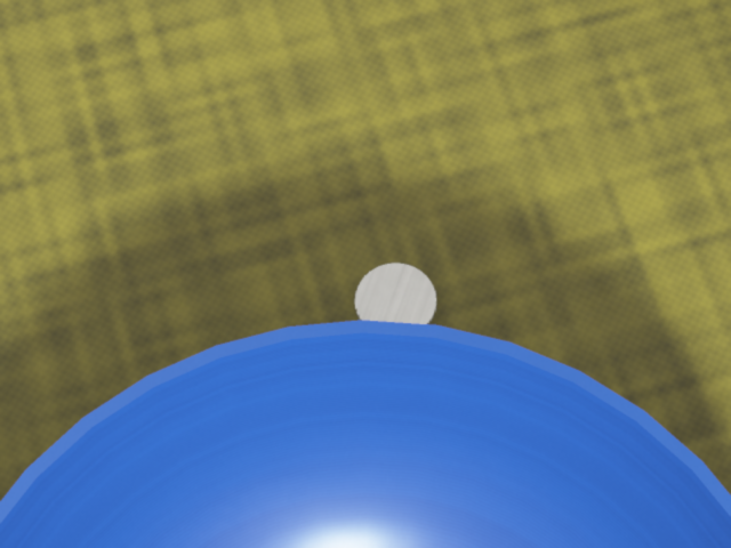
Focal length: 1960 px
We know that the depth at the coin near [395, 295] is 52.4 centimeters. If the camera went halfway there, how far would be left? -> 26.2 centimeters
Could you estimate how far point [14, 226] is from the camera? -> 53.6 centimeters
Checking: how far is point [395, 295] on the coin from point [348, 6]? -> 9.3 centimeters
